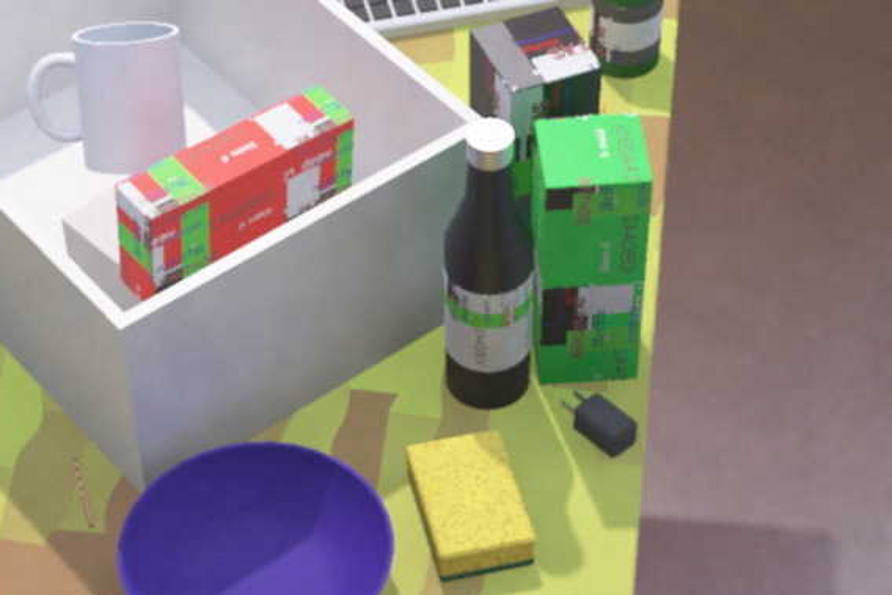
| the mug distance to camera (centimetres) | 168 |
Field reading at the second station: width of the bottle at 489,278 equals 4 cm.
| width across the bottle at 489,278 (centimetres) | 4 |
